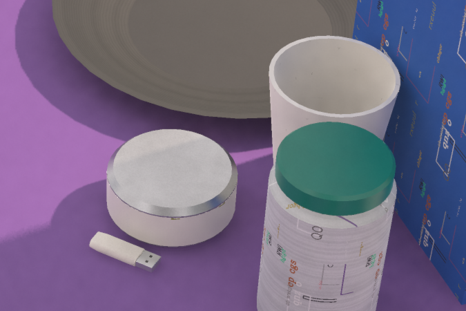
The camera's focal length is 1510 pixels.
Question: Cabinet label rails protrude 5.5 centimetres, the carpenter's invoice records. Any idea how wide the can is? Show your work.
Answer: Depth ≈ 96.7 cm
Endpoints: (107, 188), (236, 188)
Apparent size = 236 - 107 = 129 px
Physical size = depth · apparent size / focal length = 96.7 · 129 / 1510 = 8.3 cm
